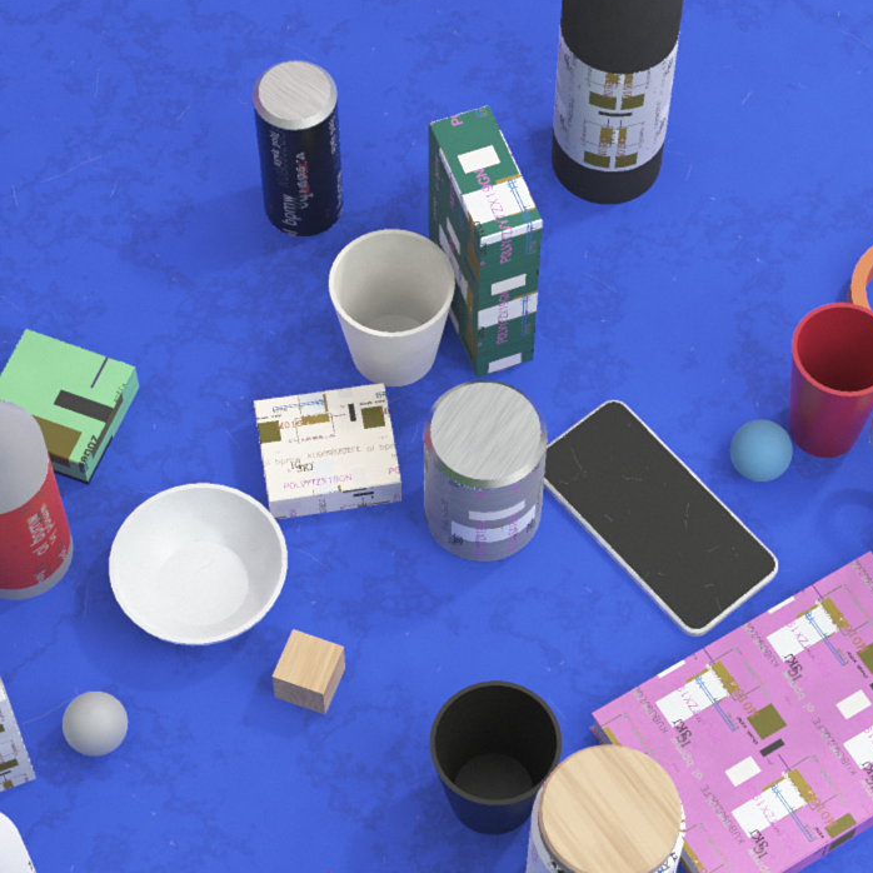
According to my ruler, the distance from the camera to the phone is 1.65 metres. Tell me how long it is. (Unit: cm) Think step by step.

Distance from the camera = 165.0 cm (your figure)
Endpoints: (570, 428), (740, 605)
Apparent span = sqrt((740 - 570)^2 + (605 - 428)^2) = 245 px
Focal length ≈ 2600 px
Actual span = distance from the camera * apparent span / focal length = 165.0 * 245 / 2600 = 15.5 cm
